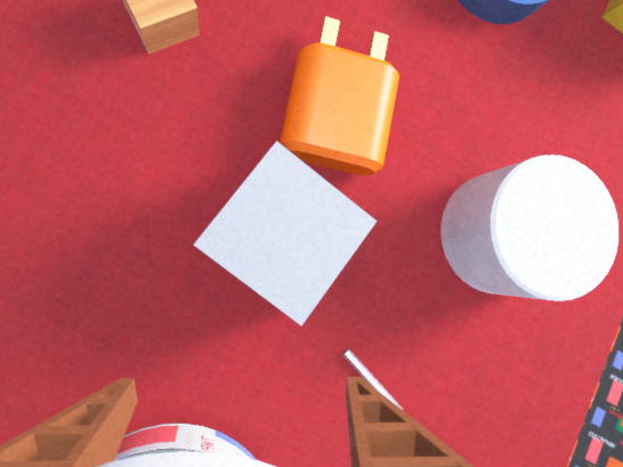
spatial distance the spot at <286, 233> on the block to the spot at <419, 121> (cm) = 9.8
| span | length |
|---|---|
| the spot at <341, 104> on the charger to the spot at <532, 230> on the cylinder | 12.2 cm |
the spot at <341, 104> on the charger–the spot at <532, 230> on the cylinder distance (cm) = 12.2
